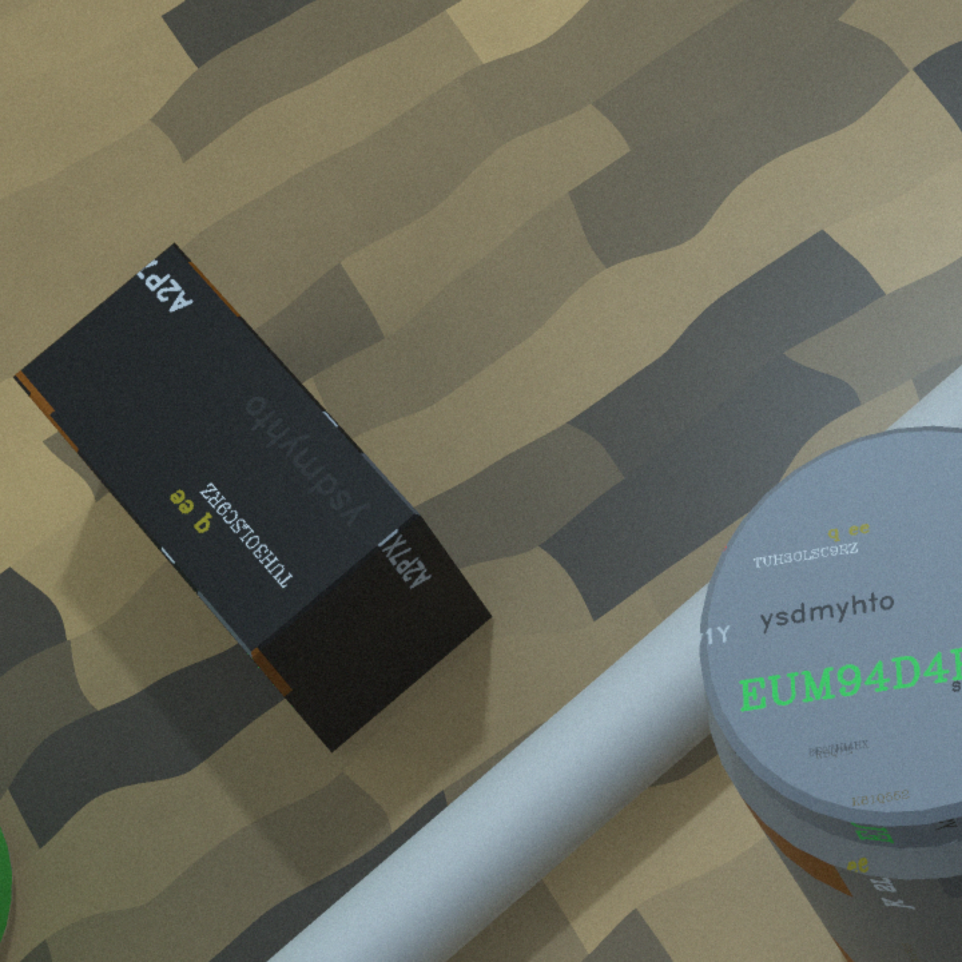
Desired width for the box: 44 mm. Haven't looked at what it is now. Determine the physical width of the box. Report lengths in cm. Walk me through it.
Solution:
Depth ≈ 95.4 cm
Edges: (173, 564), (337, 424)
Size in the image = √((337 - 173)² + (564 - 424)²) = 216 px
Focal length ≈ 4420 px
Physical size = depth · size in the image / focal length = 95.4 · 216 / 4420 = 4.7 cm
